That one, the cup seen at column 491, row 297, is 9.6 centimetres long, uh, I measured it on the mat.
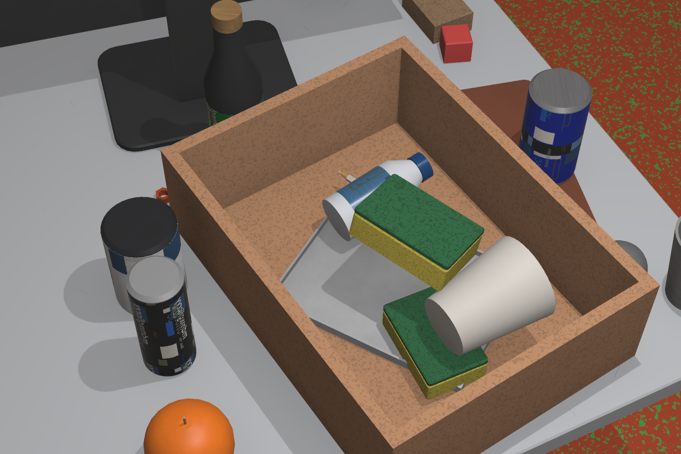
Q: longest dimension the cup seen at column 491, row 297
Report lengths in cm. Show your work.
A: True span = 9.6 cm, as given
No estimate is needed, so the answer is 9.6 cm.
